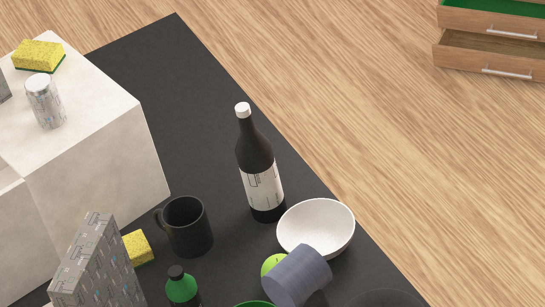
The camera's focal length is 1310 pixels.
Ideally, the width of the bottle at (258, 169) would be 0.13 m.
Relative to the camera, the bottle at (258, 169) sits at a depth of 2.66 m.
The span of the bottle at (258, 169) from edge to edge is 0.07 m.
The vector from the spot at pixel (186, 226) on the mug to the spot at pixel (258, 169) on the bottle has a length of 0.19 m.
